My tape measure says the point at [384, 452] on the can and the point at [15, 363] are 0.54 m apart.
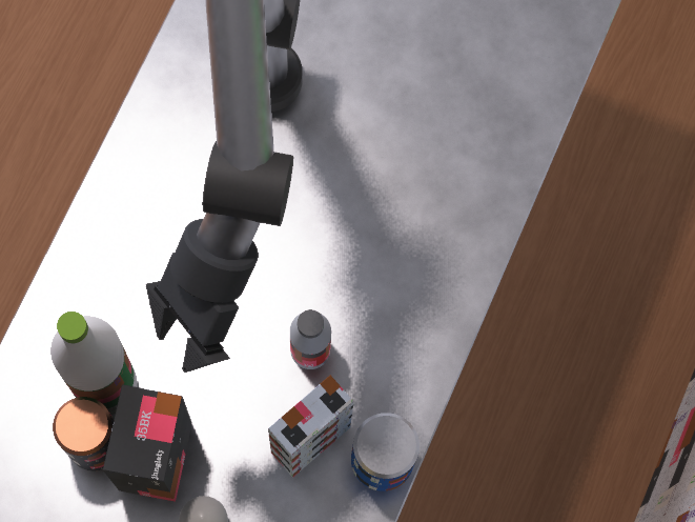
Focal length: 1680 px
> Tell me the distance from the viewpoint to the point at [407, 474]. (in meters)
2.21
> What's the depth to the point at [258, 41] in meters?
1.7
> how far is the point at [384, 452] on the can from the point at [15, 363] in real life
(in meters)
0.54
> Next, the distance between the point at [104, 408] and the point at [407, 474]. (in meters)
0.4
